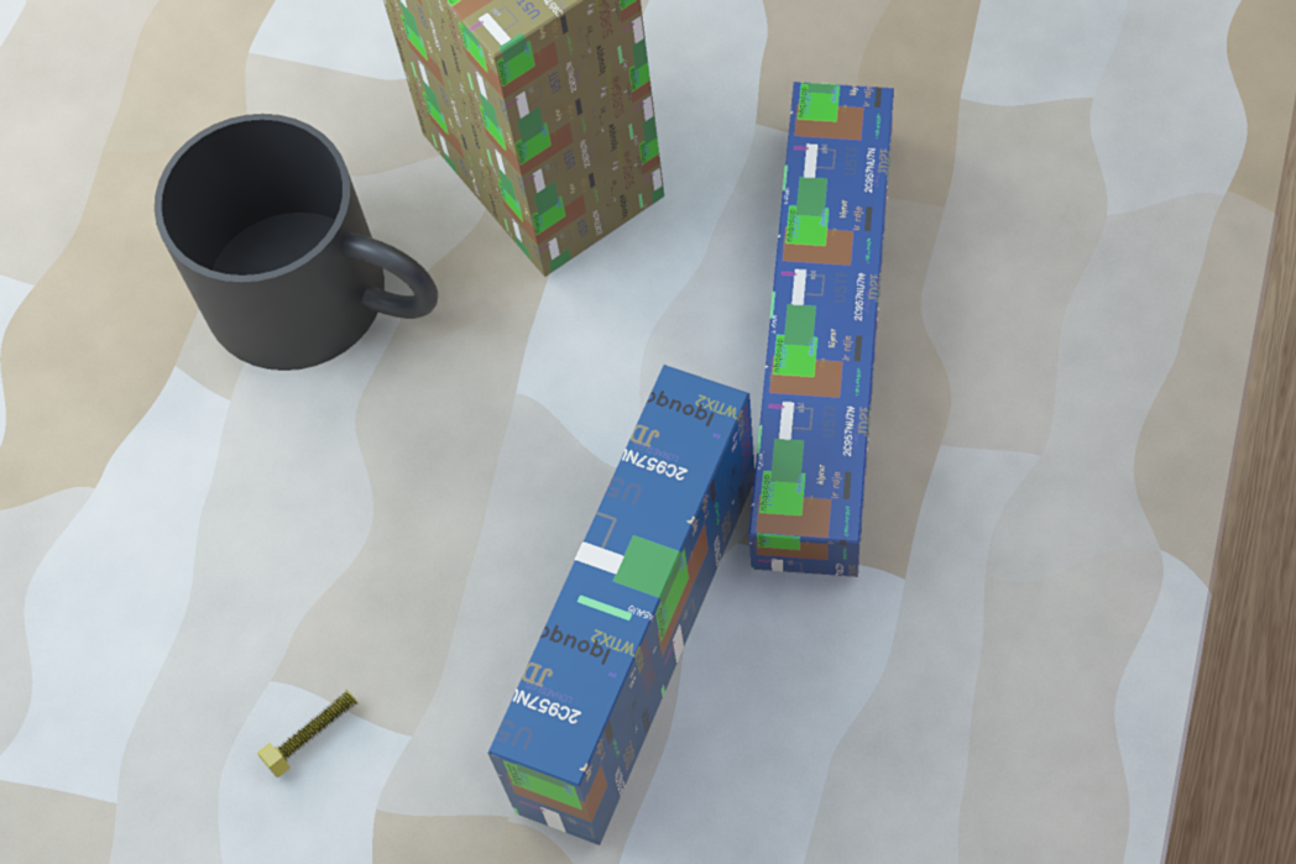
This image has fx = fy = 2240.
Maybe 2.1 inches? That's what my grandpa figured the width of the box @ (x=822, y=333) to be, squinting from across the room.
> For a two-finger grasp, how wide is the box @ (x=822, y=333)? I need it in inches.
Approximately 1.8 inches
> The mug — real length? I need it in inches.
Approximately 4.3 inches
